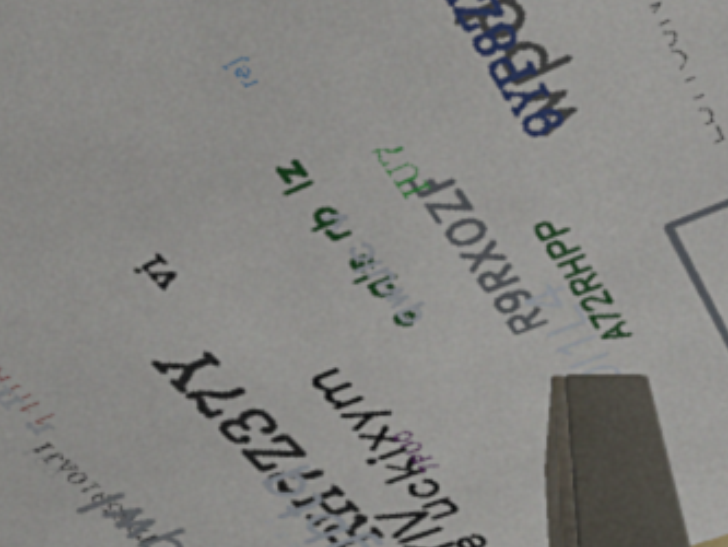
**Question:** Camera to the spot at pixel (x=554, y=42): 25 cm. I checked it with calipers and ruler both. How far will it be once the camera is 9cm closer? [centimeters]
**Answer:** 16cm

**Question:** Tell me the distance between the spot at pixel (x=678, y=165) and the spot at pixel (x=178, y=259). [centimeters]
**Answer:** Approximately 13.3cm

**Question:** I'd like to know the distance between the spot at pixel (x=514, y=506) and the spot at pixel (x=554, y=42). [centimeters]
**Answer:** Approximately 17.2cm

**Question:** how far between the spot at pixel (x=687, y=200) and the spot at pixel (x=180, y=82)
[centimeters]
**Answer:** Approximately 13cm

